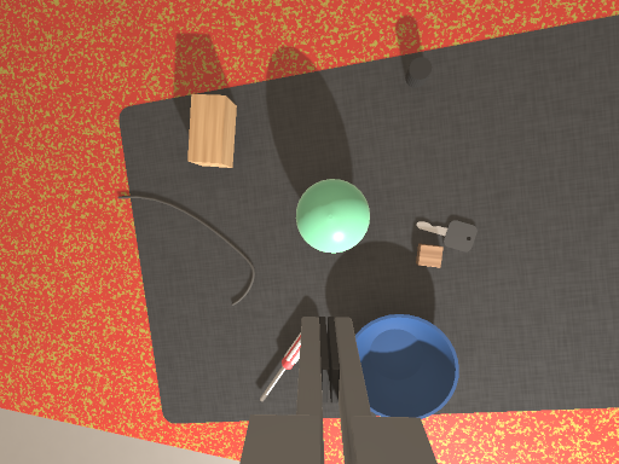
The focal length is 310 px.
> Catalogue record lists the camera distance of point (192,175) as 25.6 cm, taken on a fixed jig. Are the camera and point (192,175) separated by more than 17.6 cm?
Yes.
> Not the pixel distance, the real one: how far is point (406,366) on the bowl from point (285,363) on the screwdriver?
~9.4 cm.
